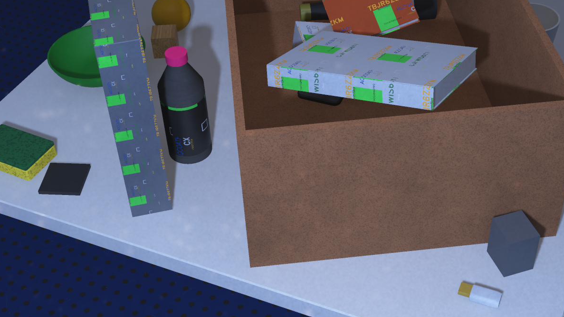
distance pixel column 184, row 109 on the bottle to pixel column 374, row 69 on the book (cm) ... 28.4
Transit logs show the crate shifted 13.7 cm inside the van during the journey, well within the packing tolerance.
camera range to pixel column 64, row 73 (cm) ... 143.1
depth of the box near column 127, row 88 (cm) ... 106.3
